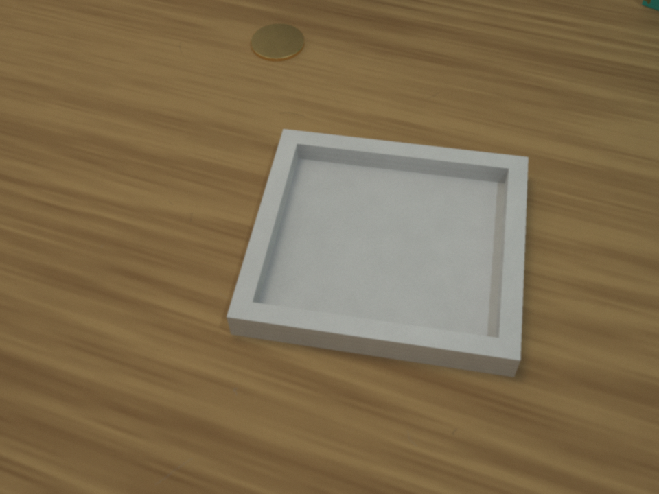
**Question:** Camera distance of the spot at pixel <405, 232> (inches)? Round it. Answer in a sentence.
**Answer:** Its depth is about 11 in.

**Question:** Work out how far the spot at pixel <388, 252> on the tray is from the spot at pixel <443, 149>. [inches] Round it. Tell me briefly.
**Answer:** Somewhere around 2 in.

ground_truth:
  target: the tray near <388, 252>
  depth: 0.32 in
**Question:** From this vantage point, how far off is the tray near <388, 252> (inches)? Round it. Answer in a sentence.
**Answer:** Roughly 10 in. The 0.32 in figure must have the wrong number or unit.

